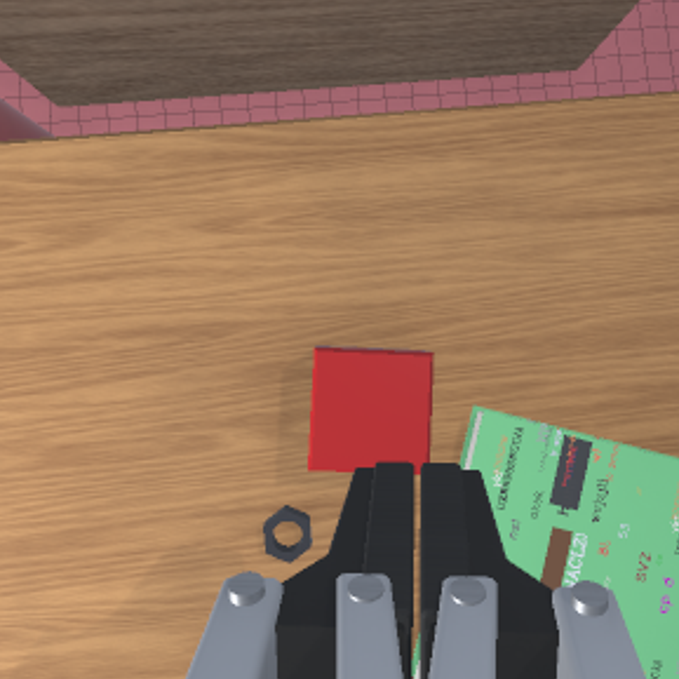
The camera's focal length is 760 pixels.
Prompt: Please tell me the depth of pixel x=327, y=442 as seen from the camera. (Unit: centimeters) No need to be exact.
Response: 25 centimeters

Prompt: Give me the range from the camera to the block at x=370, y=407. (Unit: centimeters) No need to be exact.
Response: 25 centimeters

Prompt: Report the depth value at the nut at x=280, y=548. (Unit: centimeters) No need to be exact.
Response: 28 centimeters

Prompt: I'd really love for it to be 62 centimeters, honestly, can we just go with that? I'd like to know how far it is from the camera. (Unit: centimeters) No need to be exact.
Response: 28 centimeters

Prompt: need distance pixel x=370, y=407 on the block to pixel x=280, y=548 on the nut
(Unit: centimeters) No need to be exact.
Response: 7 centimeters

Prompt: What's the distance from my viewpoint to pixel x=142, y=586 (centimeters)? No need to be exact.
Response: 29 centimeters

